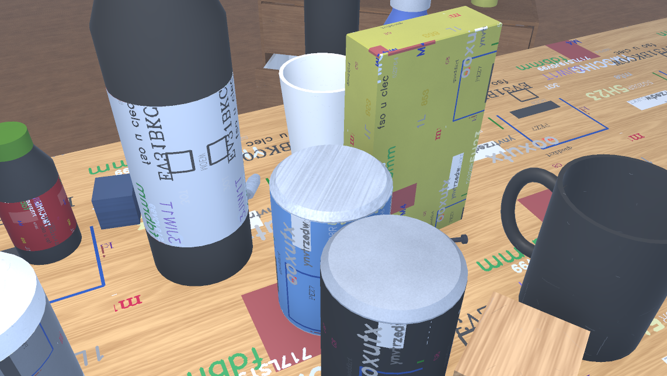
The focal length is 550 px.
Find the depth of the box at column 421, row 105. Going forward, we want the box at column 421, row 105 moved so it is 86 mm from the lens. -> 359 mm
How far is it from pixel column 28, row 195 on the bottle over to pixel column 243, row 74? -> 2211 mm
